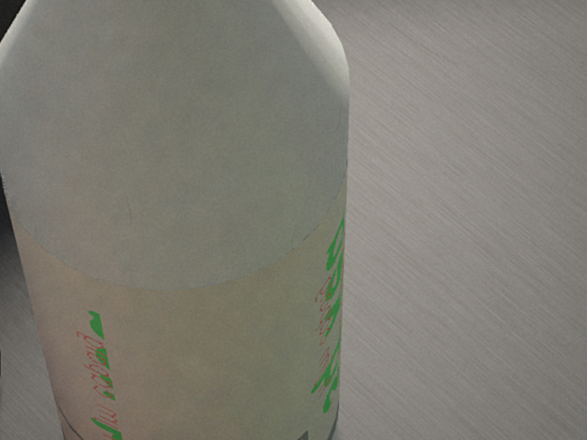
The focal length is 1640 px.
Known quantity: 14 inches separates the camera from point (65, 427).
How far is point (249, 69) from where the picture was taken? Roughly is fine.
Point (249, 69) has a depth from the camera of 10 inches.
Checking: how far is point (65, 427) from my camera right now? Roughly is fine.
The distance from the camera to point (65, 427) is 14 inches.
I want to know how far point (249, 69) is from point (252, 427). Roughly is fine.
Going straight from point (249, 69) to point (252, 427) covers 4 inches.
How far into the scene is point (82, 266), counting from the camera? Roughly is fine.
The distance between the lens and point (82, 266) is 11 inches.
